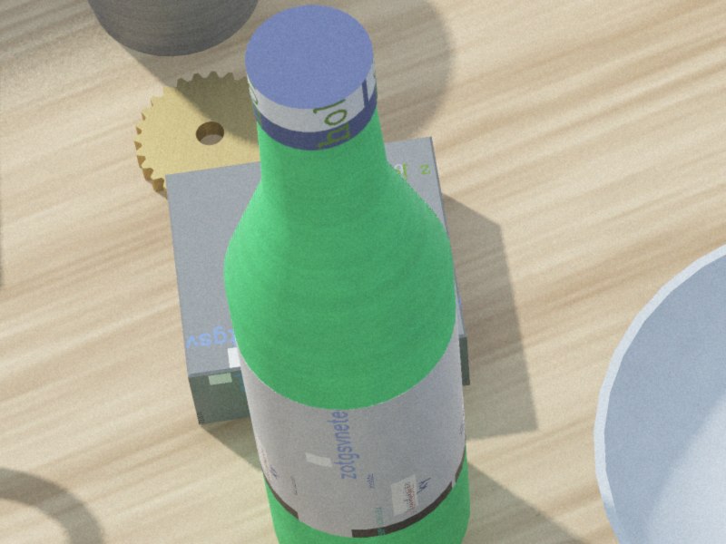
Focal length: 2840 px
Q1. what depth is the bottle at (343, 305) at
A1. 712 mm

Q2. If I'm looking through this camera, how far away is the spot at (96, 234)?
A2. 916 mm

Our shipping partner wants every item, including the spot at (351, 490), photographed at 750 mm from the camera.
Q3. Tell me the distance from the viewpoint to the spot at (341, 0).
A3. 959 mm

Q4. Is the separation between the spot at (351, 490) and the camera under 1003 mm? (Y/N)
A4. Y

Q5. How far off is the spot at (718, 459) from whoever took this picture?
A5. 854 mm

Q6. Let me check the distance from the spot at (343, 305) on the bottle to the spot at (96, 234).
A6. 220 mm

